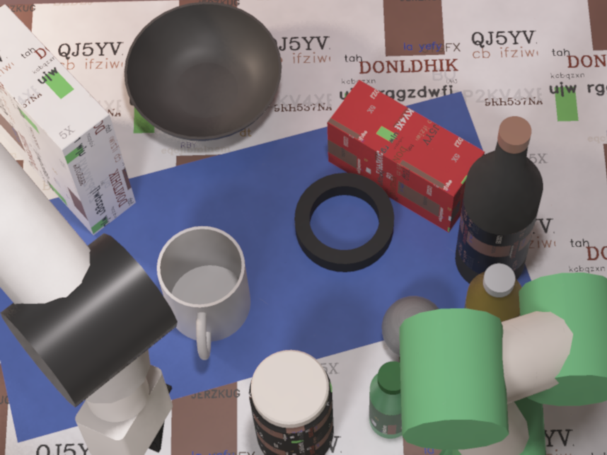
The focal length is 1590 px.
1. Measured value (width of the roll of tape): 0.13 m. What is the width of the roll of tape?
0.13 m
